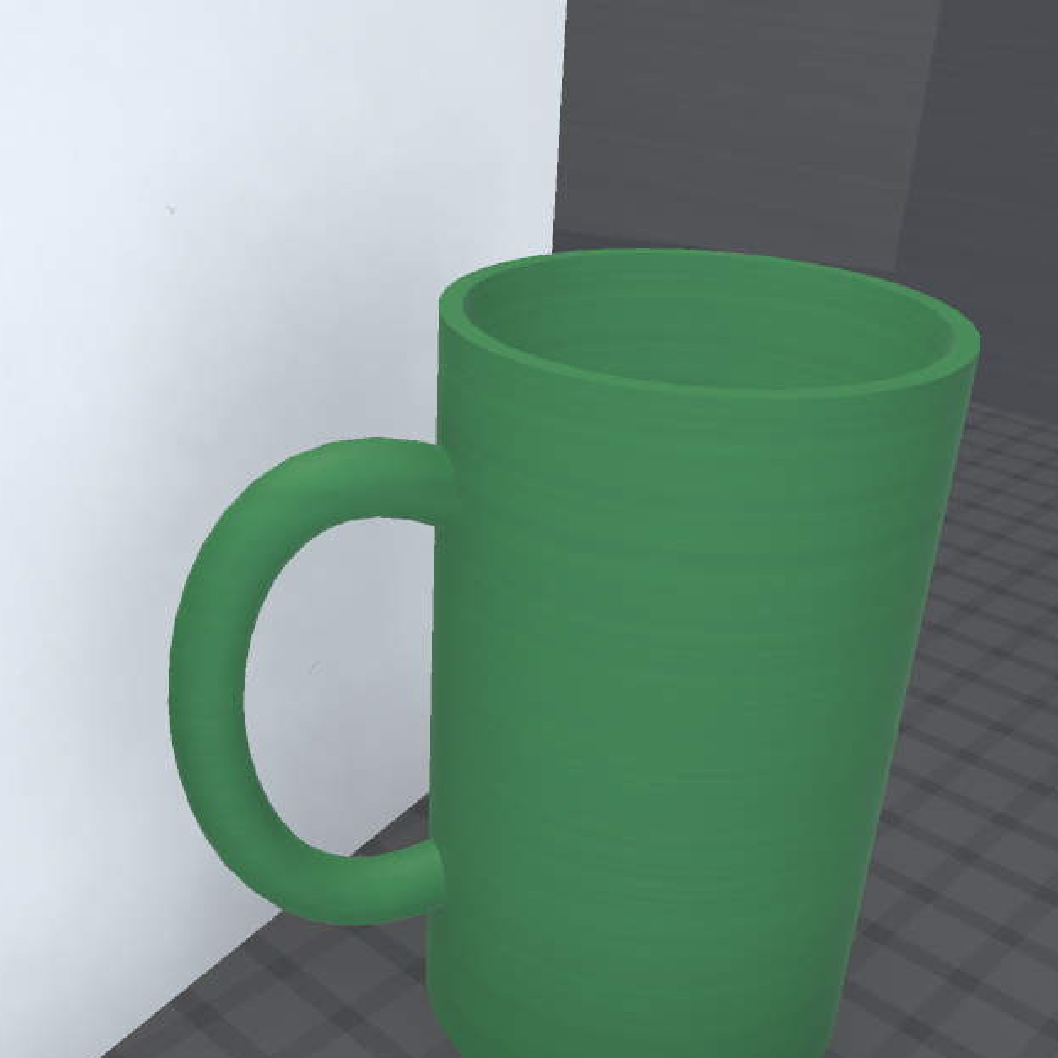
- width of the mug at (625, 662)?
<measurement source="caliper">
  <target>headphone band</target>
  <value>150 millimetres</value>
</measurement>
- Roughly 93 millimetres.
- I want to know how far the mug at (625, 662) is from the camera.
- Roughly 162 millimetres.
